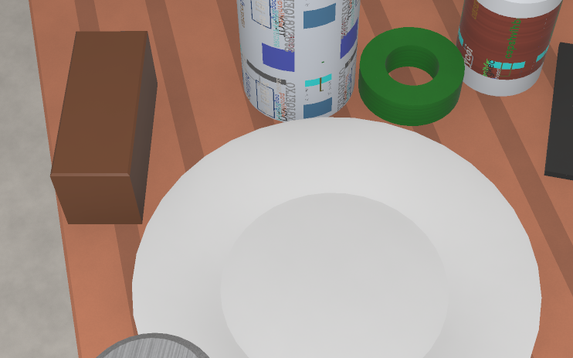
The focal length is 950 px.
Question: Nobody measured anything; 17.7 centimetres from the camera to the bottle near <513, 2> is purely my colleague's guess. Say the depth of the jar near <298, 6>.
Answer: 48.6 centimetres

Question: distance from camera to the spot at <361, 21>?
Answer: 61.8 centimetres

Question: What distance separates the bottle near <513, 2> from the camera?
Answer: 51.8 centimetres

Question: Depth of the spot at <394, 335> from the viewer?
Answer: 48.3 centimetres

